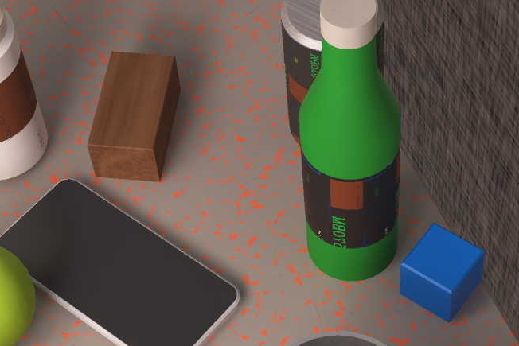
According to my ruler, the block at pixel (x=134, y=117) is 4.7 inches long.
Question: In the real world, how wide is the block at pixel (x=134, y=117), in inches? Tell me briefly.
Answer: 2.8 inches wide.

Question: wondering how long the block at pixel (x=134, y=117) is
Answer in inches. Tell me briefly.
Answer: 4.7 inches end to end.

